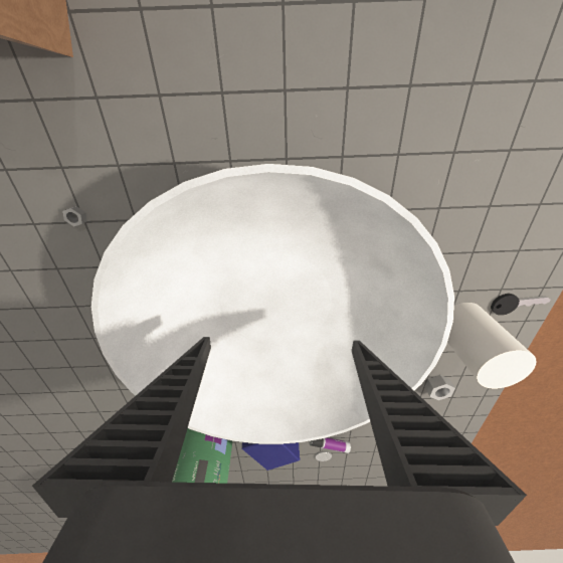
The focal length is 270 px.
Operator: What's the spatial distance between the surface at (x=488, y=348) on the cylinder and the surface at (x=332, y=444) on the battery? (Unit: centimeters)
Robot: 18.7 cm
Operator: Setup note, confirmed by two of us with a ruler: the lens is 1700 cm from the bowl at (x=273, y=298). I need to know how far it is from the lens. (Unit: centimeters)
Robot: Roughly 18.9 cm. The 1700 cm figure must have the wrong number or unit.
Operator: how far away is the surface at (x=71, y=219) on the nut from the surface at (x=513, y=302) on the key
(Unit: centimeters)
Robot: 29.9 cm
